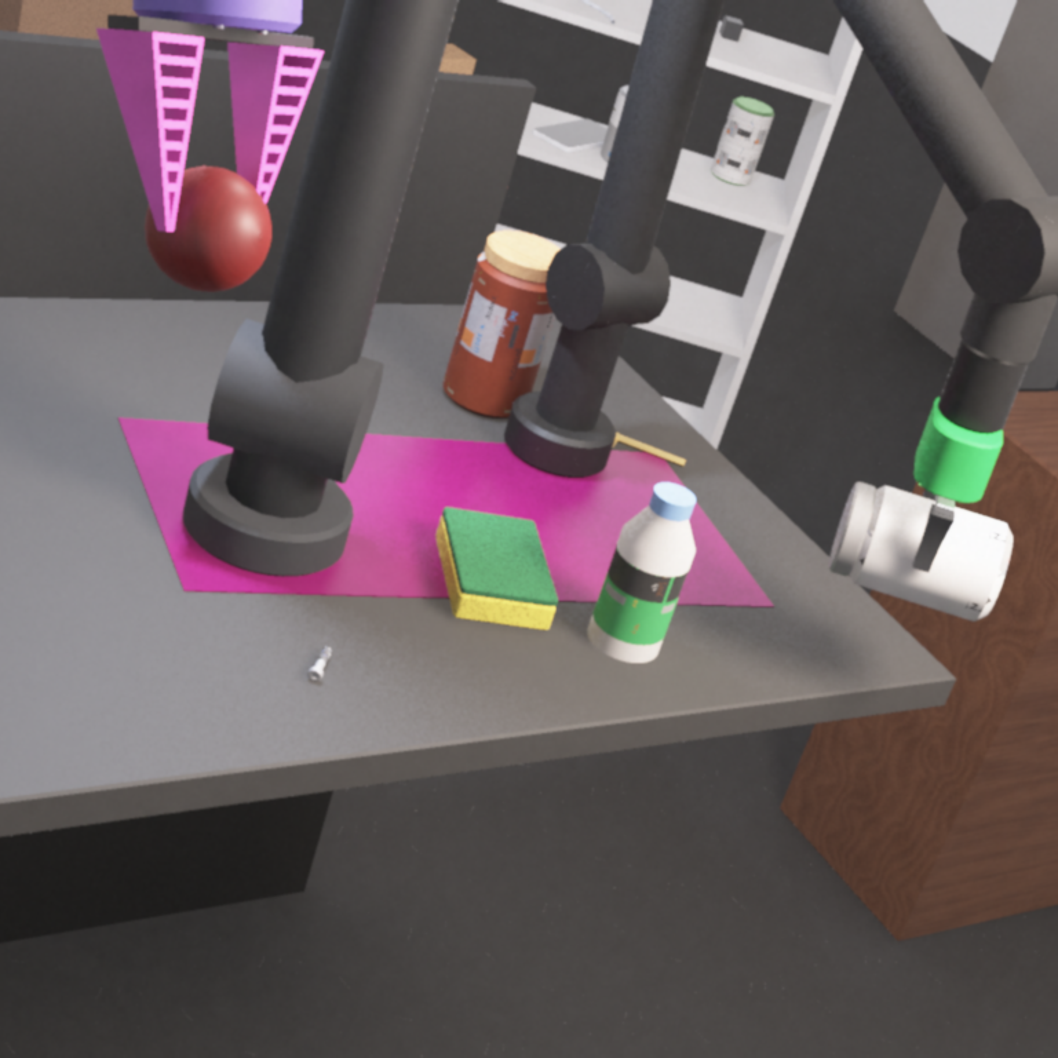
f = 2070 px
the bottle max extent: 0.13 m.
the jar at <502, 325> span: 0.15 m.
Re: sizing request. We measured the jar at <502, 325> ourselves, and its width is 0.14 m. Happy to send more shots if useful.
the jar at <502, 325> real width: 0.14 m.
